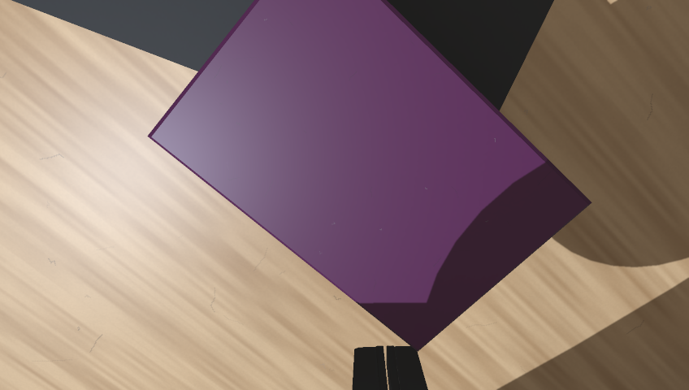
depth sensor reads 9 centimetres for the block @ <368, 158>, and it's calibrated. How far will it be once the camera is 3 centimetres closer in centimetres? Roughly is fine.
Going by the figure you gave, it's 6 centimetres.

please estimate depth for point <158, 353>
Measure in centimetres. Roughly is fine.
The depth is 19 centimetres.

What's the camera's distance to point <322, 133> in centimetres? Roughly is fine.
Depth: 9 centimetres.

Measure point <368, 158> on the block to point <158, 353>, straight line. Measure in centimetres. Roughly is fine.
Straight line: 14 centimetres.

